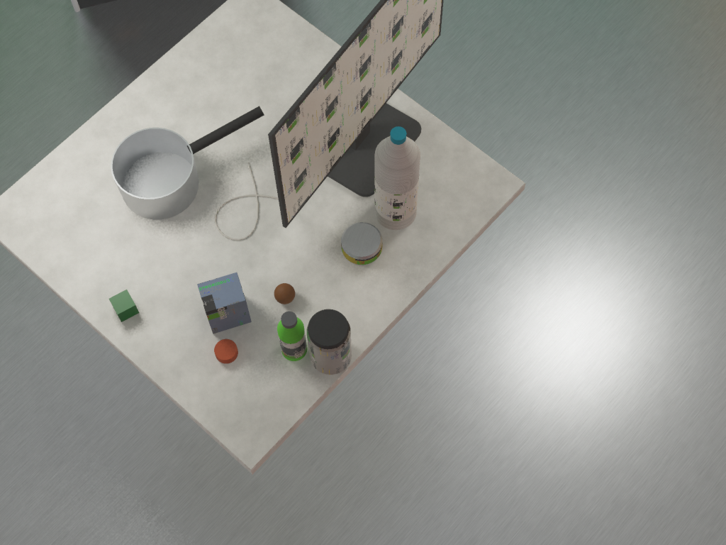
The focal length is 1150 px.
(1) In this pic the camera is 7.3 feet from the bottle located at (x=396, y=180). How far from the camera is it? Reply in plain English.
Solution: The distance from the camera to the bottle located at (x=396, y=180) is 7.3 feet.
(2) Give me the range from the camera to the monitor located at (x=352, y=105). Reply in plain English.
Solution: Measured from the camera, the monitor located at (x=352, y=105) is 7.5 feet away.
